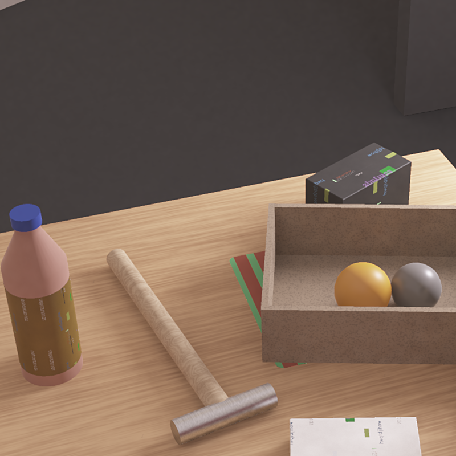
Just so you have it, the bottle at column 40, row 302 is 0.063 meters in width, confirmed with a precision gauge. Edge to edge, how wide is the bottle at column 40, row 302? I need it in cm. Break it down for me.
Actual size ≈ 6.3 cm, as given
Answer: 6.3 cm
